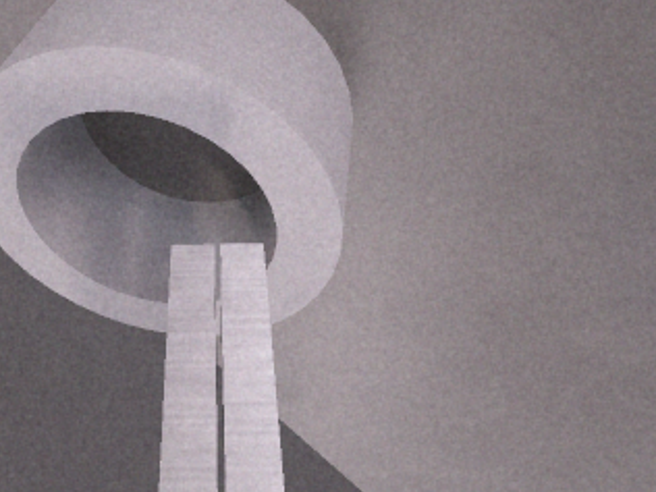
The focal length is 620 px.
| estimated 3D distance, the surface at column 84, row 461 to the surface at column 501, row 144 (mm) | 2818 |
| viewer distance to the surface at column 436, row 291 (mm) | 254 |
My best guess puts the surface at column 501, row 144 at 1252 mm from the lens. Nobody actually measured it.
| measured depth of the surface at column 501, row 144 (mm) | 200 |
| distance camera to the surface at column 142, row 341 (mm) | 1827 |
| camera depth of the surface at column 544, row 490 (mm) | 368 |
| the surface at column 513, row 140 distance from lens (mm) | 198 |
